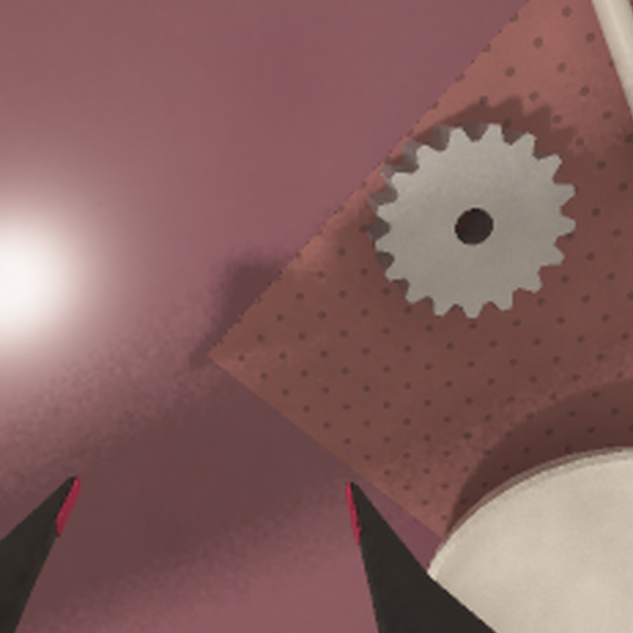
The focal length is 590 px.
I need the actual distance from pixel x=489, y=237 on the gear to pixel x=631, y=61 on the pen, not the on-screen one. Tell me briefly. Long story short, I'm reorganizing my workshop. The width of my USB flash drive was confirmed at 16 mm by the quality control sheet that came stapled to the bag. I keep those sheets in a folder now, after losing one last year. Approximately 56 mm.
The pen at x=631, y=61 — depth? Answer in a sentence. I'd say 163 mm.
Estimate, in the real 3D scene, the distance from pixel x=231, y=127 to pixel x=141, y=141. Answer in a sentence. I get 27 mm.
